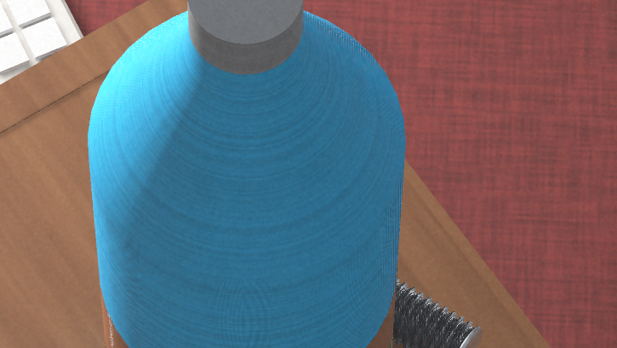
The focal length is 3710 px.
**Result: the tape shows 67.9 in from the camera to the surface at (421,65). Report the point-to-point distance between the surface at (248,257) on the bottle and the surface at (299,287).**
About 0.8 in.

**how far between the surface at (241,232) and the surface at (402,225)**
About 11.2 in.

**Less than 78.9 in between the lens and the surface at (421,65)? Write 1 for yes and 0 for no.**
1

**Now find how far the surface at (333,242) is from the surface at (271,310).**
About 1.2 in.

